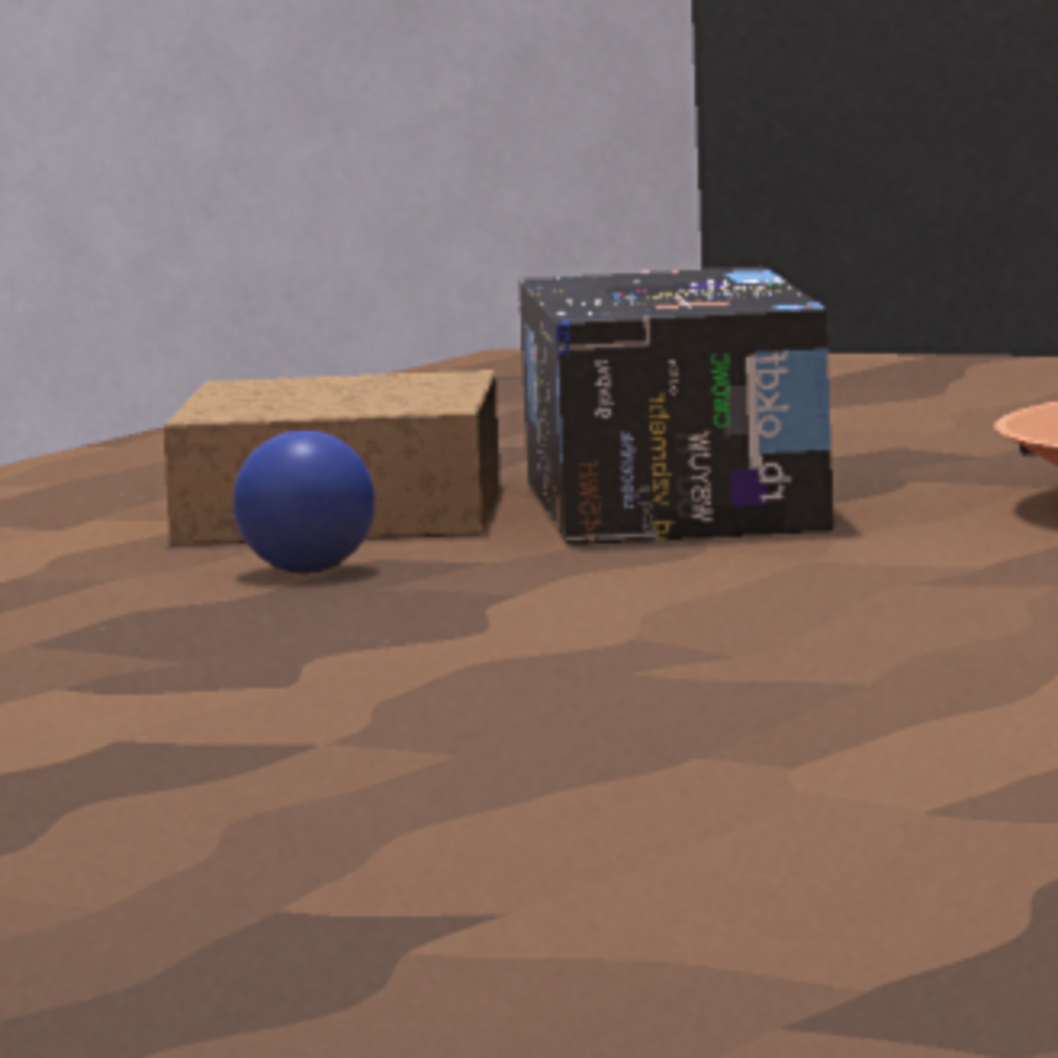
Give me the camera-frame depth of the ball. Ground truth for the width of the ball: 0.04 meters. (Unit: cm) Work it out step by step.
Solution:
Actual size ~ 4.0 cm (your figure)
Edges: (254, 452), (354, 552)
Size in pixels = sqrt((354 - 254)**2 + (552 - 452)**2) = 141 px
Focal length ~ 4710 px
Depth = focal length * actual size / size in pixels = 4710 * 4.0 / 141 = 133.6 cm
